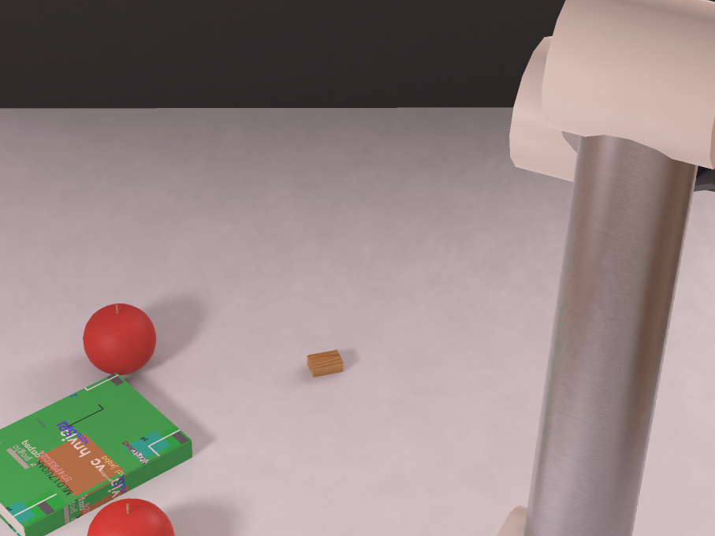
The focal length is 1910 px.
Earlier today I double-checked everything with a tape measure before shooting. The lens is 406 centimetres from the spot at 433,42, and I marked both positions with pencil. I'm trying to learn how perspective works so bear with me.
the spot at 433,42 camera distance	406 centimetres.
